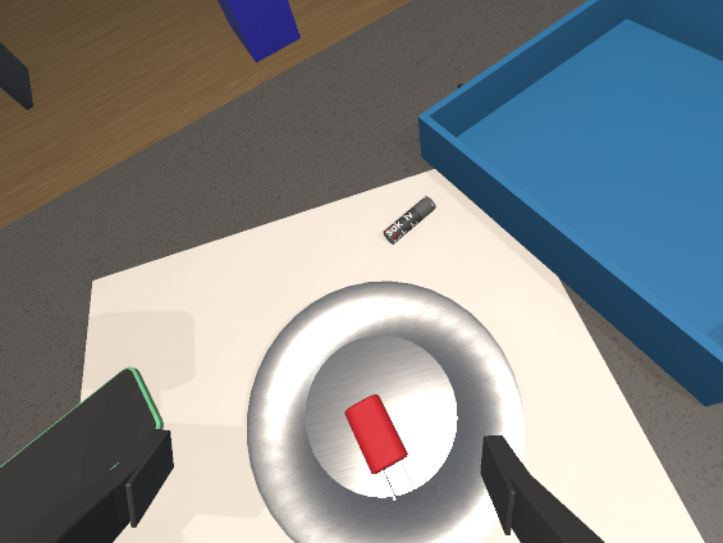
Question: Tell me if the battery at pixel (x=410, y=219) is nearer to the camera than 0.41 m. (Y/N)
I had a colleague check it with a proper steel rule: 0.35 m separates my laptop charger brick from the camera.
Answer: Y

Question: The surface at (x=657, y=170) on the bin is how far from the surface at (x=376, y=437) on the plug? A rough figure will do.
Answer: 0.31 m

